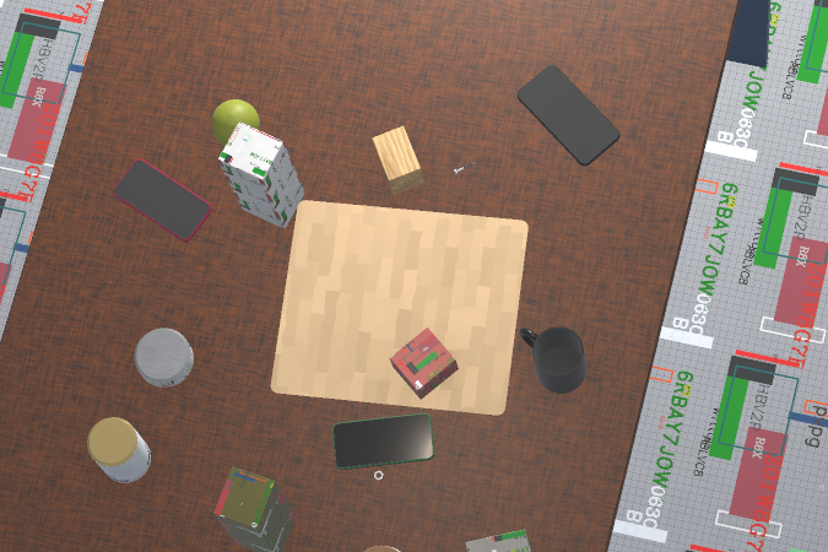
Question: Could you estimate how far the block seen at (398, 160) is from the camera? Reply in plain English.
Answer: Estimated at 418 centimetres.

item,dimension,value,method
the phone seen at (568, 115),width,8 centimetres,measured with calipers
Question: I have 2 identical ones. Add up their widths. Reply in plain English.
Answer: That comes to 16 centimetres.

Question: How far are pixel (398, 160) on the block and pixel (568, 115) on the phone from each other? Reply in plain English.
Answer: I get 29 centimetres.

